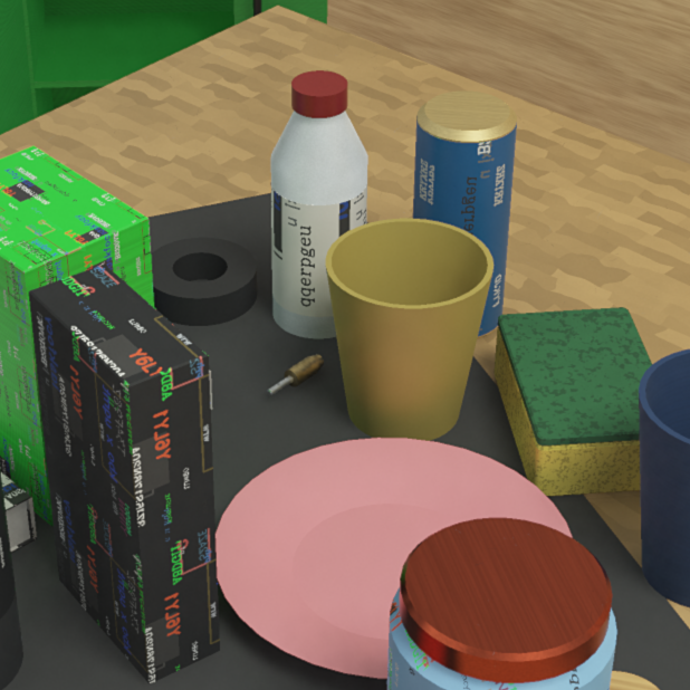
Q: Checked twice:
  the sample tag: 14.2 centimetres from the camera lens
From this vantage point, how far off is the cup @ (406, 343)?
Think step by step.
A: Real size ≈ 11.5 cm
Edge pixels: (409, 219), (409, 438)
Size in pixels = 438 - 219 = 219 px
Focal length ≈ 1840 px
Distance from the camera = focal length * real size / size in pixels = 1840 * 11.5 / 219 = 96.6 cm
